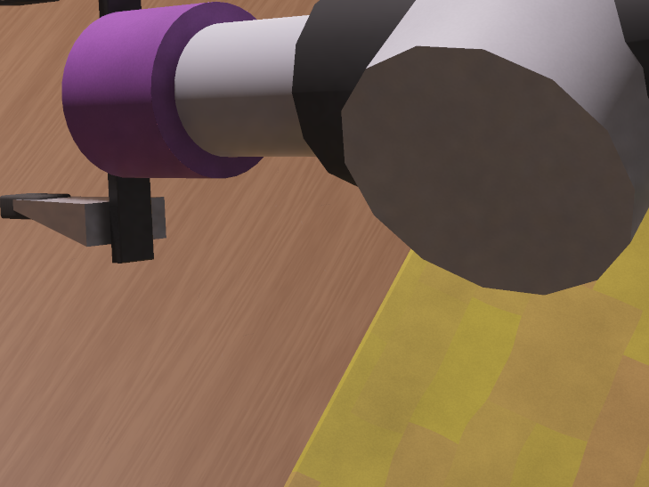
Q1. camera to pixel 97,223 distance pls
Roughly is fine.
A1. Relative to the camera, pixel 97,223 sits at a depth of 64 cm.

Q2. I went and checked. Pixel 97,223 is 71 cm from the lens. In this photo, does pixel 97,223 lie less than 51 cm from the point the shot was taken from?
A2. No.

